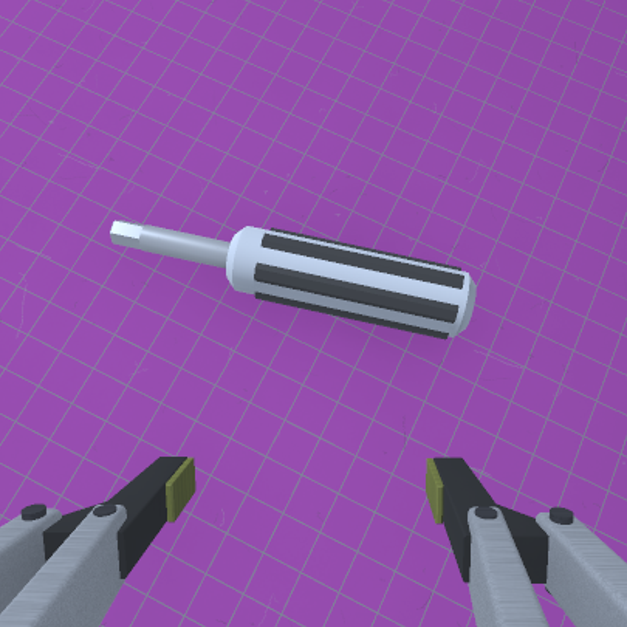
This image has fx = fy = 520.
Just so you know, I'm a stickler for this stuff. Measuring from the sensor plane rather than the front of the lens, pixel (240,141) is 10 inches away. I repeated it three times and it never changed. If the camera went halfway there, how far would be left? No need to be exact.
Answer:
That would be 5 inches.
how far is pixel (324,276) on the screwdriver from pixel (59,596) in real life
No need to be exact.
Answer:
The direct distance between pixel (324,276) on the screwdriver and pixel (59,596) works out to 5 inches.
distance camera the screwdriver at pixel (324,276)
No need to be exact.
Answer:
Along the camera's viewing axis, the screwdriver at pixel (324,276) is 8 inches out.
